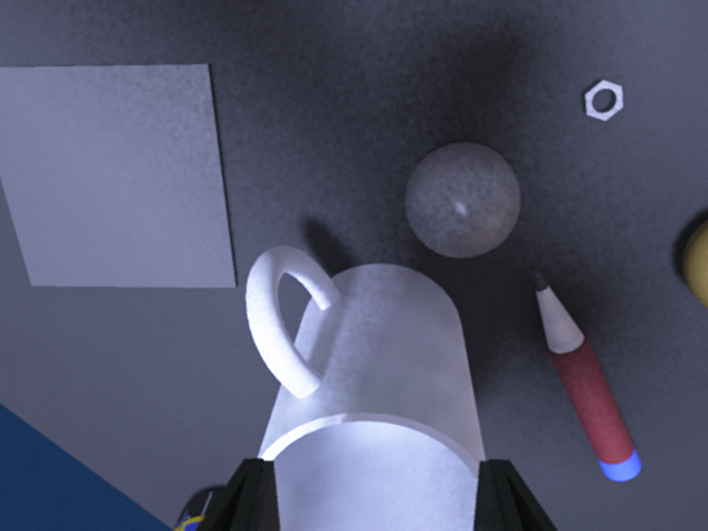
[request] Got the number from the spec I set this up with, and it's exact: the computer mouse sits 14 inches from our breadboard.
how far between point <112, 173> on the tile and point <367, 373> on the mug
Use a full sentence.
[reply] In the real scene, point <112, 173> on the tile and point <367, 373> on the mug are separated by 5.6 inches, point to point.
